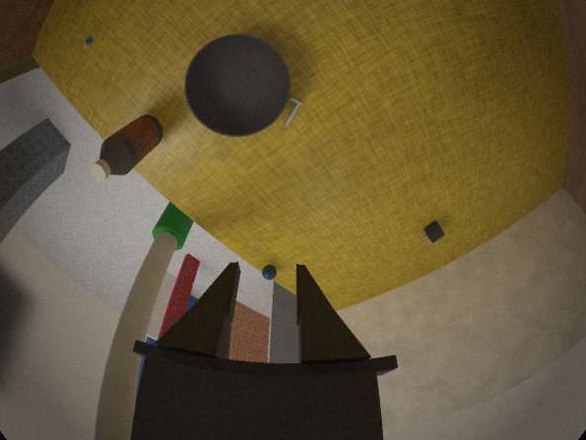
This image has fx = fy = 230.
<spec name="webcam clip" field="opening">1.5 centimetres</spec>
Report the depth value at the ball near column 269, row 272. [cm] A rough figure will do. 57
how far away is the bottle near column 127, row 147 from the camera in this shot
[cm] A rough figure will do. 26
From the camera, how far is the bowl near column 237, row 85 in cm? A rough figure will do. 30
